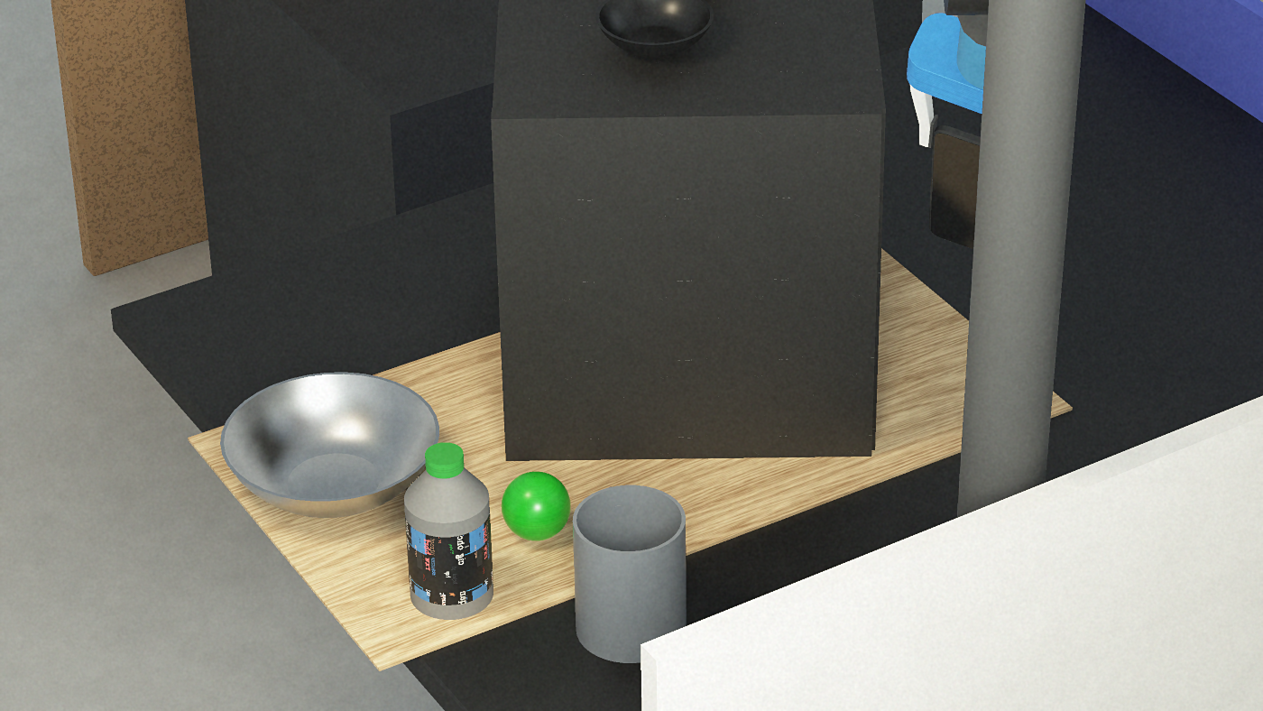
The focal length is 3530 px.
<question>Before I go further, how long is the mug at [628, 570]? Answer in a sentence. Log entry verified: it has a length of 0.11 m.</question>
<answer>That's given as 0.11 m.</answer>
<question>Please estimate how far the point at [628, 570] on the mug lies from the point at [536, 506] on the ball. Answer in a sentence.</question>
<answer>It comes to 0.13 m.</answer>
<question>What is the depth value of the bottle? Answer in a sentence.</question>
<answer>The camera is 2.19 m from the bottle.</answer>
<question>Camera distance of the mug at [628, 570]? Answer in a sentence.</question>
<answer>That's 2.15 m.</answer>
